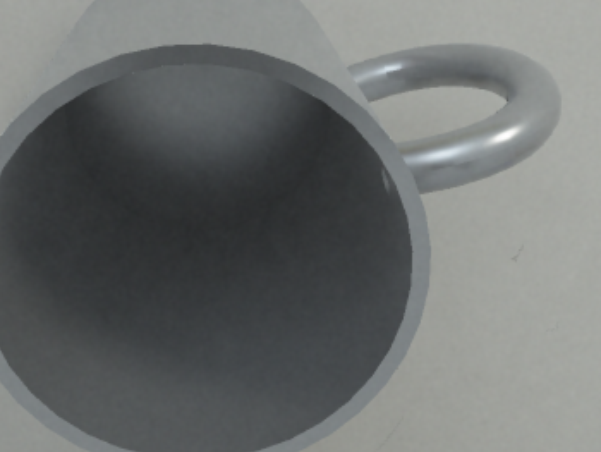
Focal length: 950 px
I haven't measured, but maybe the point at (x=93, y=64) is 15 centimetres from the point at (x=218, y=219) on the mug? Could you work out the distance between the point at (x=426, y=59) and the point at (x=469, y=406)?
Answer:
12.2 centimetres
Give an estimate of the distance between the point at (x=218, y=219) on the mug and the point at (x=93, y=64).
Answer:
12.3 centimetres
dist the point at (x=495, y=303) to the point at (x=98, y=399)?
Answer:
14.5 centimetres
